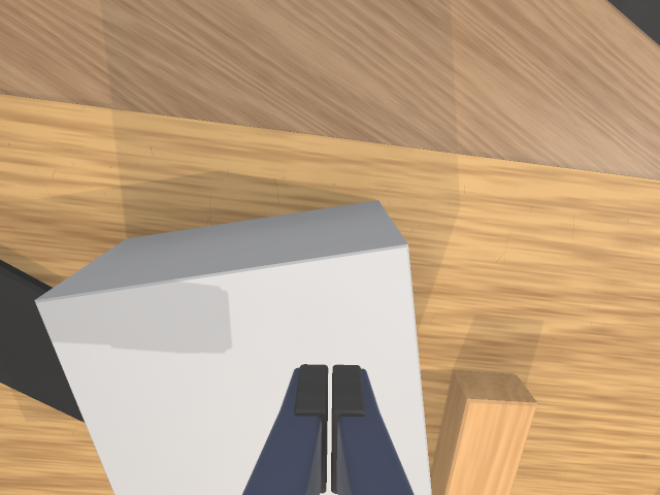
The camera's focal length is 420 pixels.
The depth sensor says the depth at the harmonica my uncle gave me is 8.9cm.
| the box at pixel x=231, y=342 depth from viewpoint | 16cm |
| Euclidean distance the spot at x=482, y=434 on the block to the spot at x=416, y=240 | 12cm |
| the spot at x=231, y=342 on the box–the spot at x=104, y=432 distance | 7cm |
